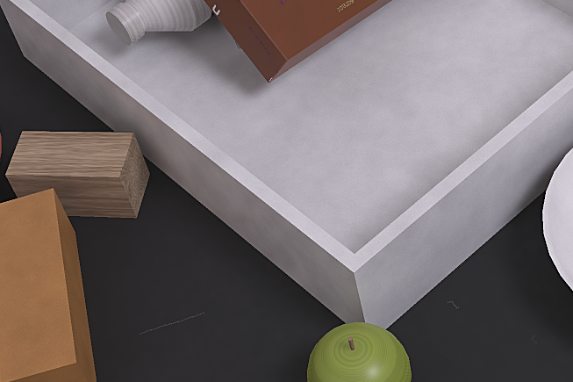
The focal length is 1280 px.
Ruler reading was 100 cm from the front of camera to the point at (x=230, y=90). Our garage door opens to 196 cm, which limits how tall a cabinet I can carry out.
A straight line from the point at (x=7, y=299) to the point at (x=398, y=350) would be 26 cm long.
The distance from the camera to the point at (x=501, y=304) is 84 cm.
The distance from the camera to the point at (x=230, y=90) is 100 cm.
